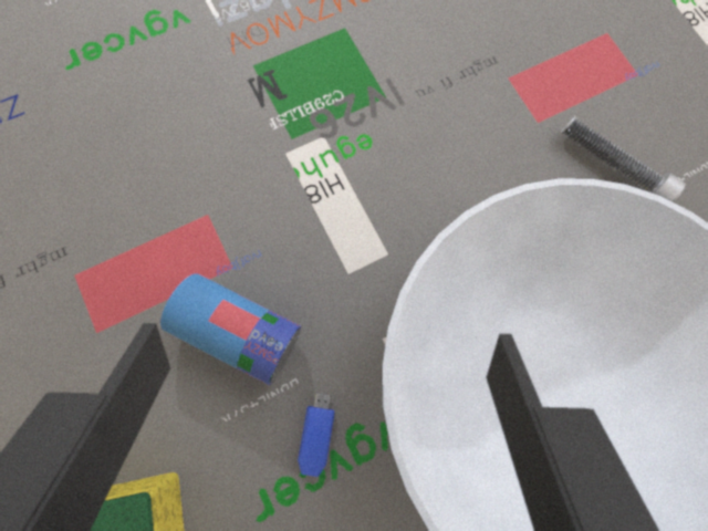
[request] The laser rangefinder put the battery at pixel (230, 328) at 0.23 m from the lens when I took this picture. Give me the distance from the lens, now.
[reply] 0.23 m
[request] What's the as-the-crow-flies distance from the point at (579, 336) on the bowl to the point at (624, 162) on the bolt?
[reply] 0.13 m
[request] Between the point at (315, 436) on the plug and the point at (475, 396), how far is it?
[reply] 0.1 m
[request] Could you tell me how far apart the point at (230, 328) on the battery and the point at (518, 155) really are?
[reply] 0.23 m
